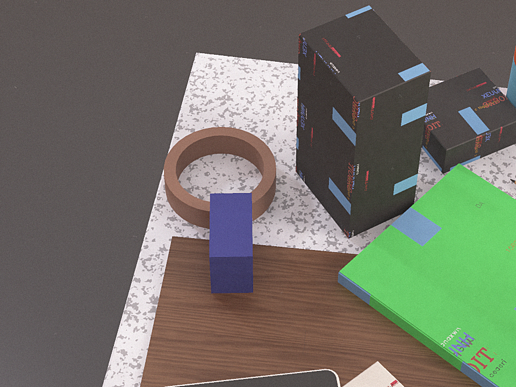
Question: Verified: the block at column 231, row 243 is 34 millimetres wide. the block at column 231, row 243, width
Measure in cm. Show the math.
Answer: Actual size ≈ 3.4 cm (given)
So the width is 3.4 cm.
